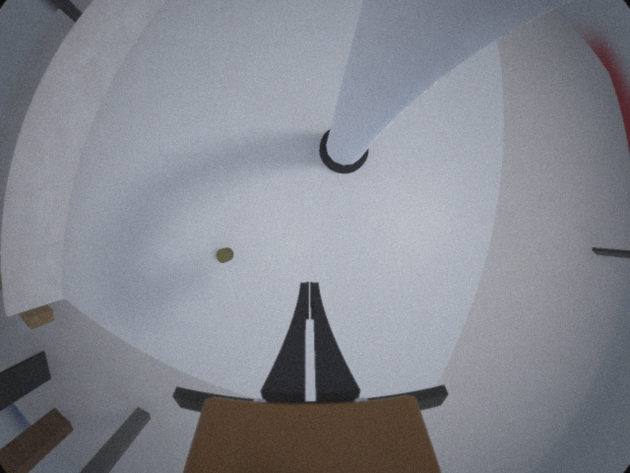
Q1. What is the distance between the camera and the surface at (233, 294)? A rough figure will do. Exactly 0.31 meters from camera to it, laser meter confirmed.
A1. 0.31 meters

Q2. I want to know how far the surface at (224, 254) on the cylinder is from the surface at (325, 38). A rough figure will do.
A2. about 0.37 meters

